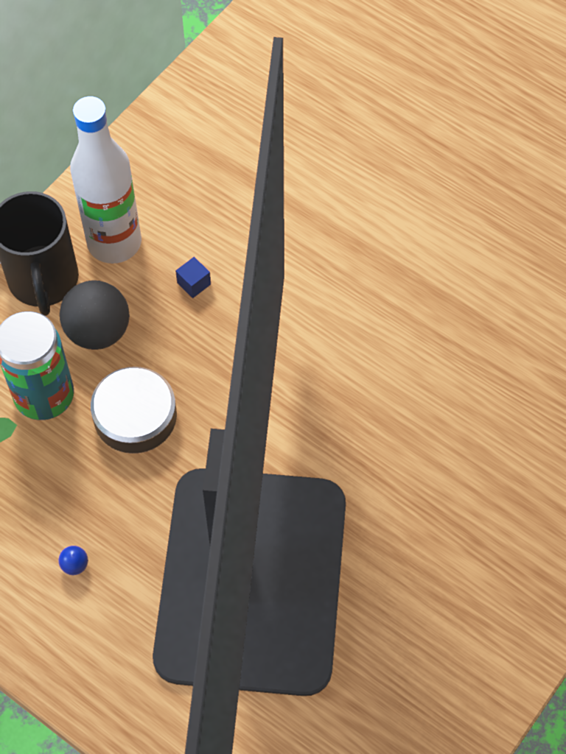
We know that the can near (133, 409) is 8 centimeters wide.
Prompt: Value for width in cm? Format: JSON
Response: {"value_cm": 8}

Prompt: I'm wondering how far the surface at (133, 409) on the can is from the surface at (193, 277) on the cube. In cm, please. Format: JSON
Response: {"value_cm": 16}

